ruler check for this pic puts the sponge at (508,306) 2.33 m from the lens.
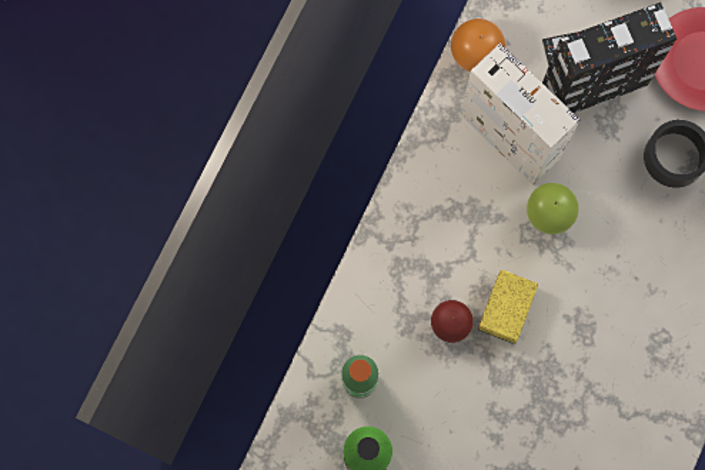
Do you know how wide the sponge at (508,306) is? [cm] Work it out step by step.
Depth ≈ 233.0 cm (given)
Endpoints: (490, 300), (527, 314)
Size in pixels = √((527 - 490)² + (314 - 300)²) = 40 px
Focal length ≈ 1590 px
Physical size = depth · size in pixels / focal length = 233.0 · 40 / 1590 = 5.9 cm
